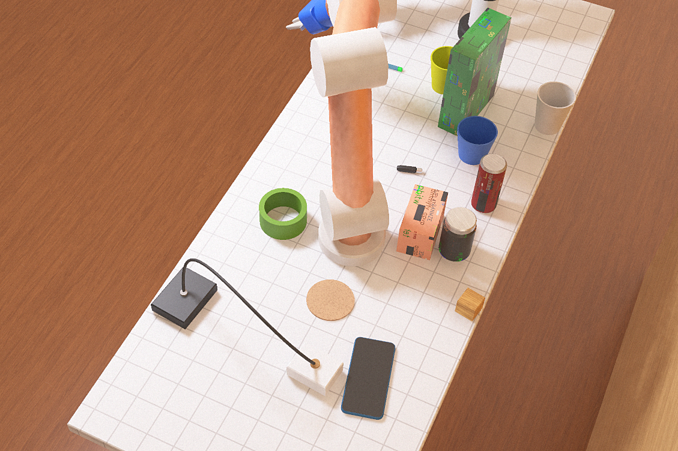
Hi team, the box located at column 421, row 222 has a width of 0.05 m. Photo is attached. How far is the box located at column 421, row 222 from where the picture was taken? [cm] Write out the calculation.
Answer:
Real size ≈ 5.0 cm (from the question)
Opposite edges: (404, 216), (439, 227)
Size in pixels = √((439 − 404)² + (227 − 216)²) = 37 px
Focal length ≈ 970 px
Depth = focal length × real size / size in pixels = 970 × 5.0 / 37 = 131.1 cm
